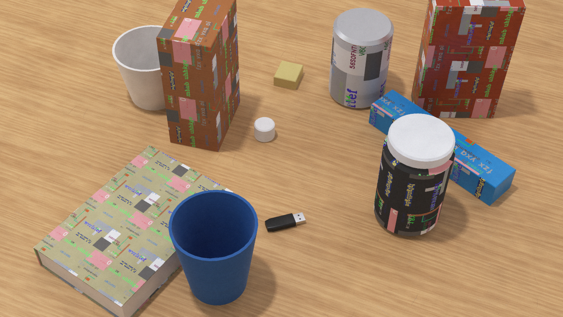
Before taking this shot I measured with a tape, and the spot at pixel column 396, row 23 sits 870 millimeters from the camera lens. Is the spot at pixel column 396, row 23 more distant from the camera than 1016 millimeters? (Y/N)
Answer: N
